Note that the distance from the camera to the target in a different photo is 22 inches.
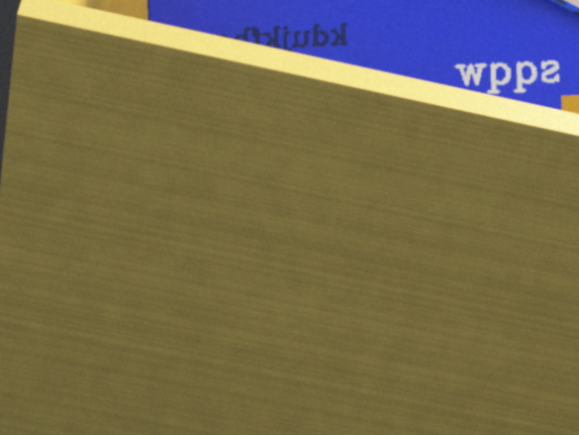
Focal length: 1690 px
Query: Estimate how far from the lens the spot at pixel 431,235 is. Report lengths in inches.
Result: 17.7
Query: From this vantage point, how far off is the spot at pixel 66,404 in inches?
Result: 21
